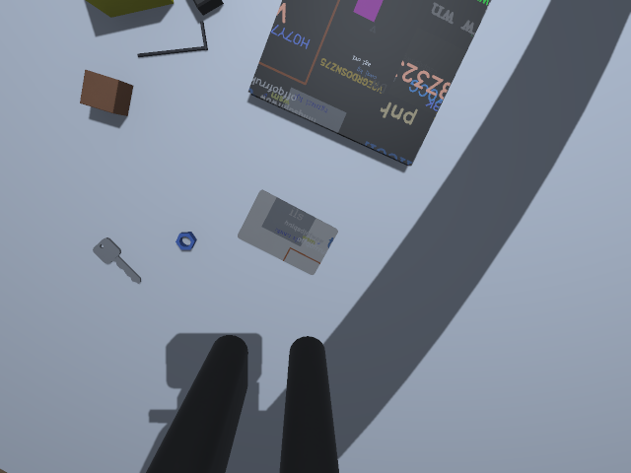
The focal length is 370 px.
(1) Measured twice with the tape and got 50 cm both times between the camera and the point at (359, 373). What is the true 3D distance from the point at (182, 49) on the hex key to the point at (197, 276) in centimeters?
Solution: 26
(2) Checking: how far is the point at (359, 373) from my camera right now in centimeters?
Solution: 50
